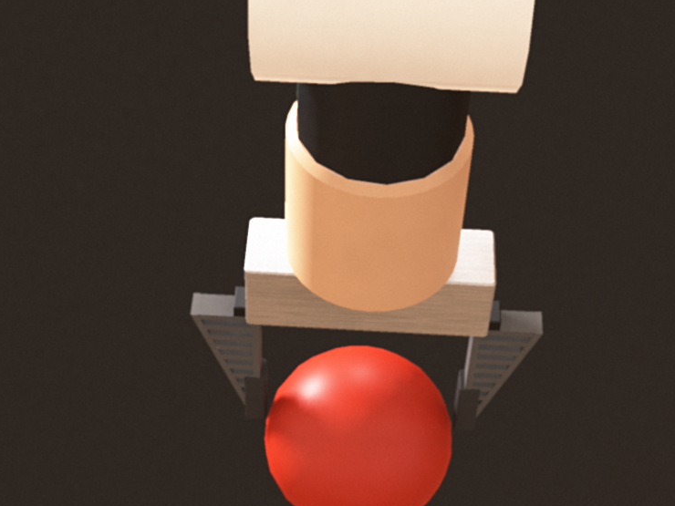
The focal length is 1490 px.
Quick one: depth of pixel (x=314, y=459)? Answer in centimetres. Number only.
62.5
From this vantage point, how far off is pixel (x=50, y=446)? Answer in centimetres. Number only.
118.6
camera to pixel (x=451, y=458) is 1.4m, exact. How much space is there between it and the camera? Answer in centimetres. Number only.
140
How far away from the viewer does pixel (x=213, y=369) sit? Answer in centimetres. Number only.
116.2
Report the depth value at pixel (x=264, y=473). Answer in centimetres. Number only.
130.2
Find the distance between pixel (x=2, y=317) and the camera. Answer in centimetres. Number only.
102.9
